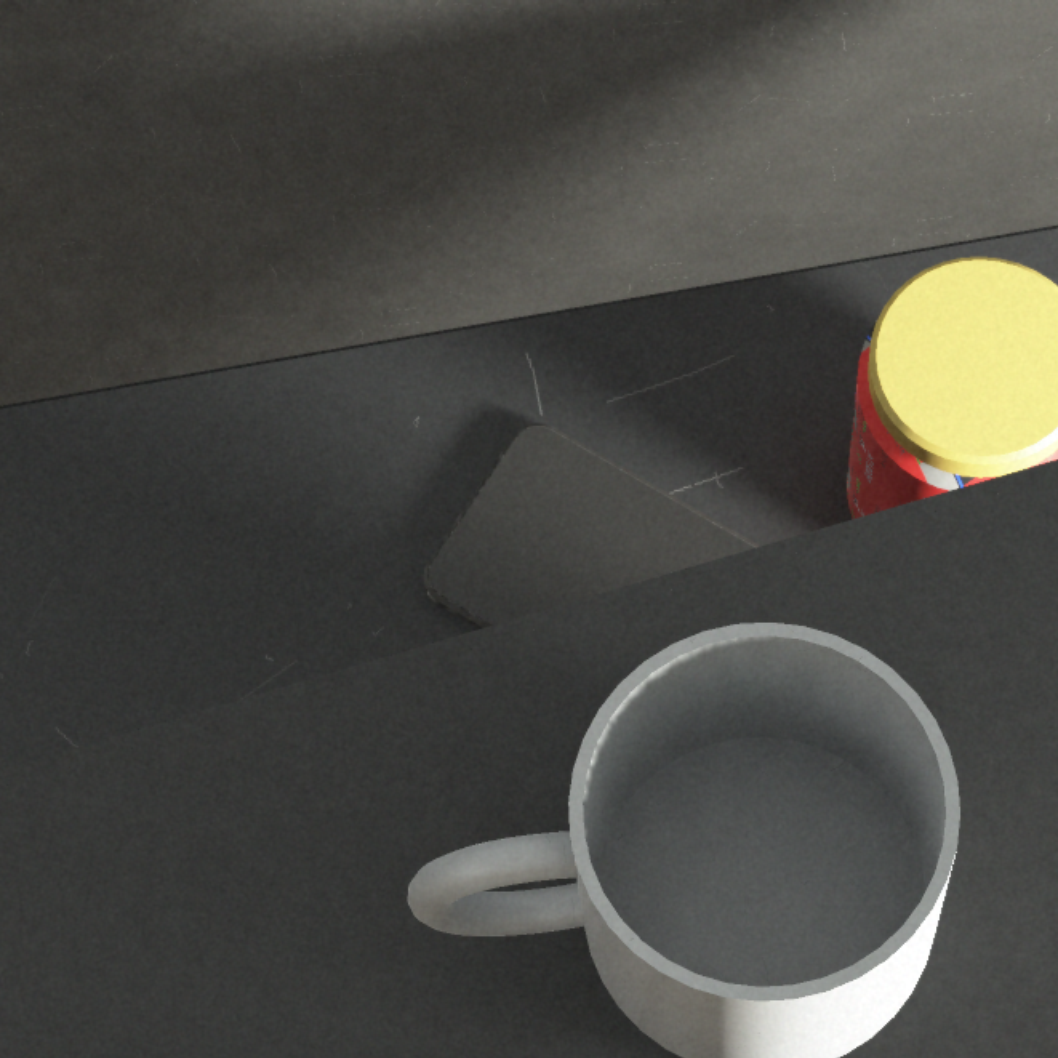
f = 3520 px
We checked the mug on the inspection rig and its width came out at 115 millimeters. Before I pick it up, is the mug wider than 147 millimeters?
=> No.
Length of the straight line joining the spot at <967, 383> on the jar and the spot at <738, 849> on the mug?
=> About 416 millimeters.
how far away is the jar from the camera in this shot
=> About 1485 millimeters.
